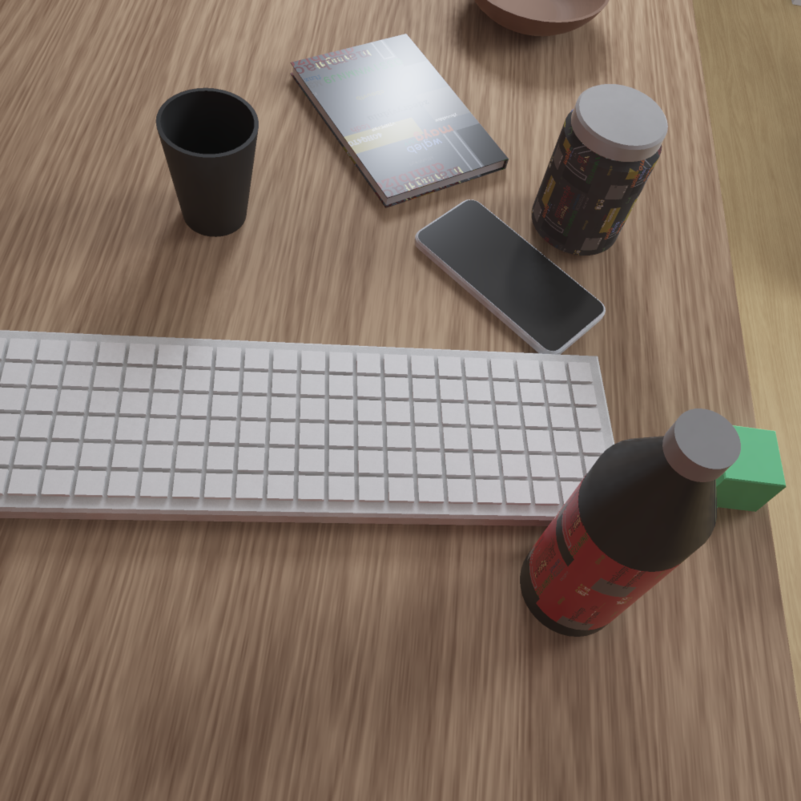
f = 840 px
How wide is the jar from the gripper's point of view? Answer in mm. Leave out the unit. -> 71
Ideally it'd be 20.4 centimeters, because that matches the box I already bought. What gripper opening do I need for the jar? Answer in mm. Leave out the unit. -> 71
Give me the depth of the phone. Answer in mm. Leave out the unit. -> 648
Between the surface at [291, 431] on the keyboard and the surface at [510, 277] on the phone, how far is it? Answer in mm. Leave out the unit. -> 220
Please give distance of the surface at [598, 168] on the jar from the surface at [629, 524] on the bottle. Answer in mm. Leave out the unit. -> 303
